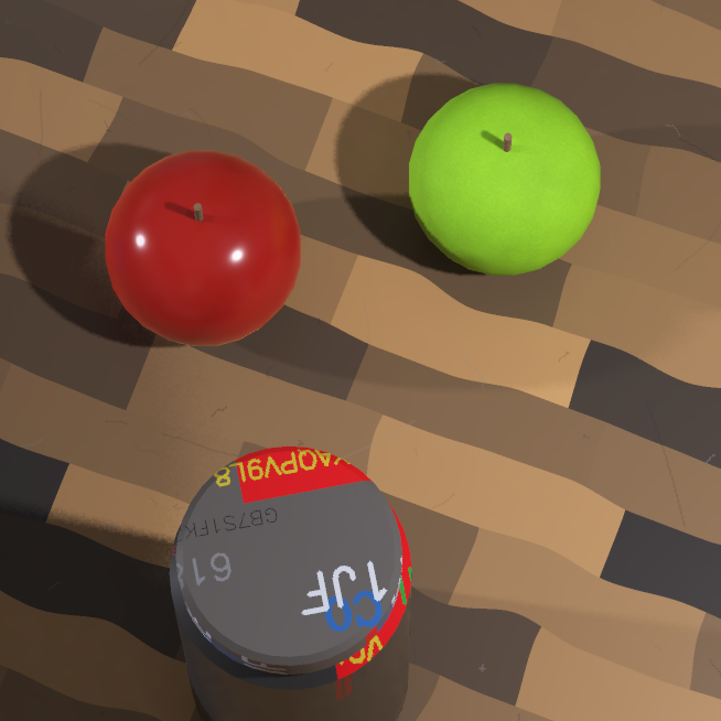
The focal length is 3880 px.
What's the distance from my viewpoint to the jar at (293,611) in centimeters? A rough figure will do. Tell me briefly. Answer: Seen from the camera, the jar at (293,611) lies at a depth of 106 cm.
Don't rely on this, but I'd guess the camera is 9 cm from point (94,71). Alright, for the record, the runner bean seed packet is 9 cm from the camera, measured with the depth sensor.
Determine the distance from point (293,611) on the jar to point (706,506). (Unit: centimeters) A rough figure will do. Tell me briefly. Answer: The vector from point (293,611) on the jar to point (706,506) has a length of 21 cm.
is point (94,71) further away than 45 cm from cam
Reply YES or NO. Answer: YES
